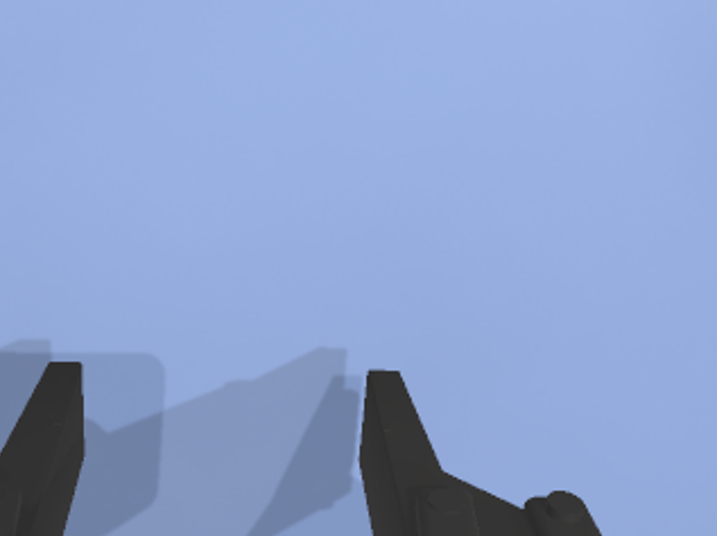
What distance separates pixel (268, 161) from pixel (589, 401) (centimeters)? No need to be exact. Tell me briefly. Close to 7 cm.
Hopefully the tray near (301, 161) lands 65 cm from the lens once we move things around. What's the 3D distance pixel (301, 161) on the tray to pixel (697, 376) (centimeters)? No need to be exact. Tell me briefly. approx 8 cm
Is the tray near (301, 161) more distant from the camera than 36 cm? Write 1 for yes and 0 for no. 0
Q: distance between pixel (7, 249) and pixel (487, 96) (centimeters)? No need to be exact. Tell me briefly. About 8 cm apart.
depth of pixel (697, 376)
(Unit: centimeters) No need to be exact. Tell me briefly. 18 cm or so.
